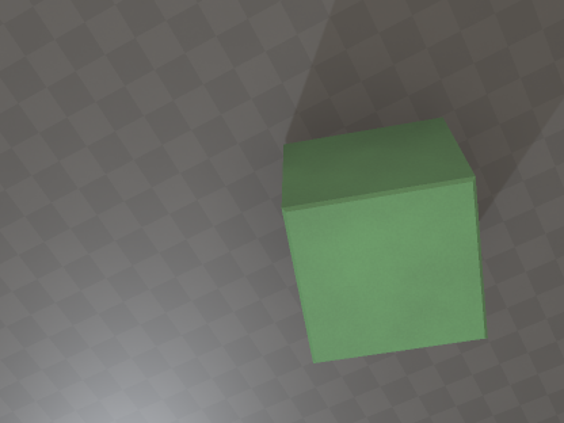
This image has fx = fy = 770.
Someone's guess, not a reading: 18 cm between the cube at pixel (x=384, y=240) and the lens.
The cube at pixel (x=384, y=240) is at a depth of 24 cm.
